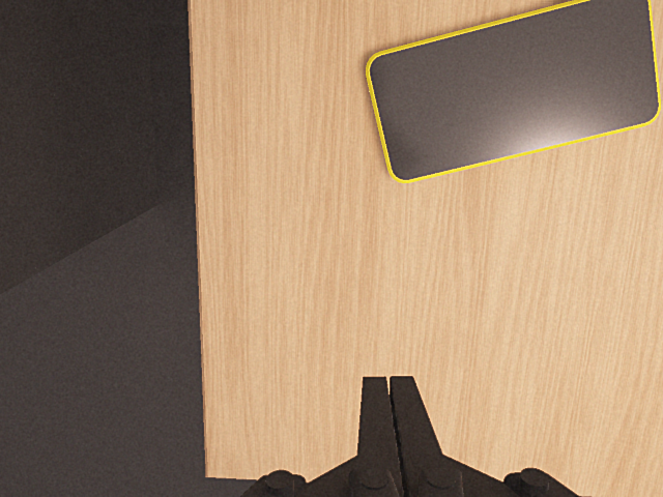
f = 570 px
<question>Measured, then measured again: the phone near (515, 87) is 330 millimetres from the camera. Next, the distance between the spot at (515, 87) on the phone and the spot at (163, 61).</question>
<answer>Straight line: 1151 millimetres.</answer>
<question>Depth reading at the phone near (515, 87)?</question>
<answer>It's 330 millimetres.</answer>
